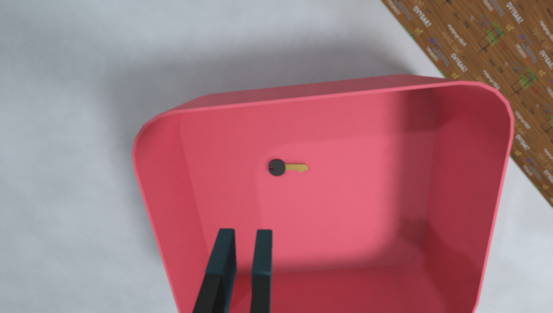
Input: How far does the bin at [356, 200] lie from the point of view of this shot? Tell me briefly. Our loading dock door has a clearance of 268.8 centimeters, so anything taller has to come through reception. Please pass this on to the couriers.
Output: 28.6 centimeters from the camera.
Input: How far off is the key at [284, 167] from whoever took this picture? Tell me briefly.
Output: It's 27 centimeters away.
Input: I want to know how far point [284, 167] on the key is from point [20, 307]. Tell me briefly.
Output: Roughly 41.1 centimeters.
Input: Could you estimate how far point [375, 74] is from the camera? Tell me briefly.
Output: Point [375, 74] sits about 24.4 centimeters away.
